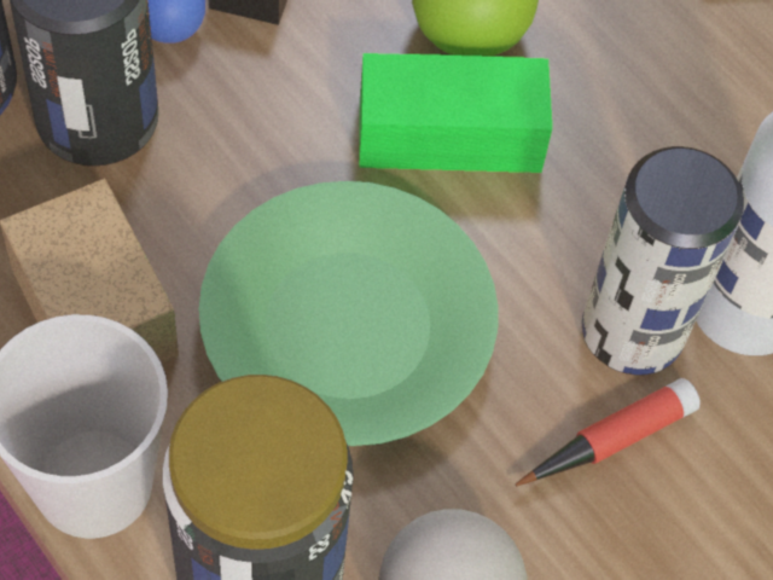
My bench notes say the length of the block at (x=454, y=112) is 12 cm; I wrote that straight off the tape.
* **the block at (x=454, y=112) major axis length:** 12 cm
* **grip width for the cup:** 9.6 cm
